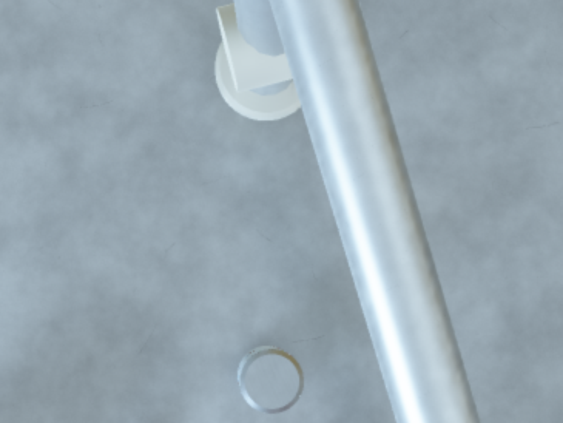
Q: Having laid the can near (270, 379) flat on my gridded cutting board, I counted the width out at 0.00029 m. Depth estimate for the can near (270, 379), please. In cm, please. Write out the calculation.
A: 0.00029 m can't be right, so I'll go by the picture.
True size ≈ 5.6 cm
Endpoints: (246, 355), (294, 403)
Size in the image = √((294 − 246)² + (403 − 355)²) = 68 px
Focal length ≈ 1790 px
Distance = focal length × true size / size in the image = 1790 × 5.6 / 68 = 147.4 cm
